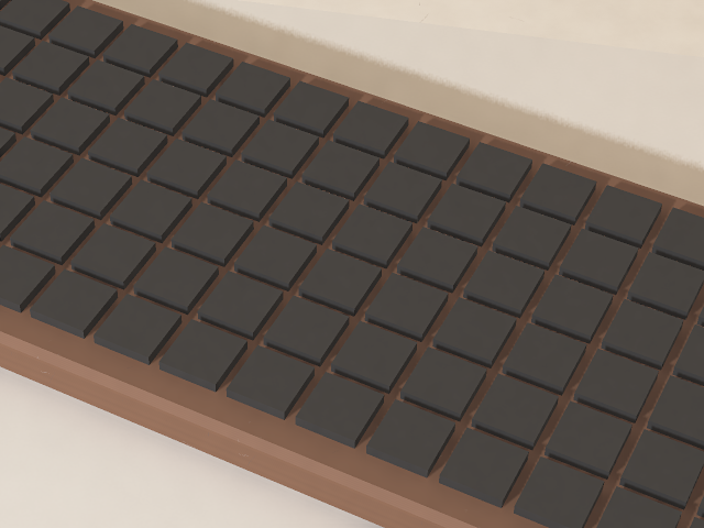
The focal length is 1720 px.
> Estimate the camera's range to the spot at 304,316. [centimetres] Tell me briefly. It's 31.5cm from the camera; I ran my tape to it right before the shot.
31.5cm.
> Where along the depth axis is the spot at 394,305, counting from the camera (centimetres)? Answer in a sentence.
The depth is 31.7cm.
